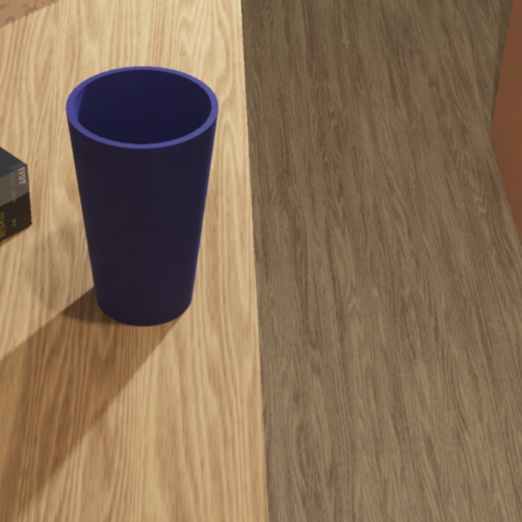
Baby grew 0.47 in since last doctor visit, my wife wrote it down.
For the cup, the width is 2.2 in.
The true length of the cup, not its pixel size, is 4.6 in.
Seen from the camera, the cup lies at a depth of 23.1 in.
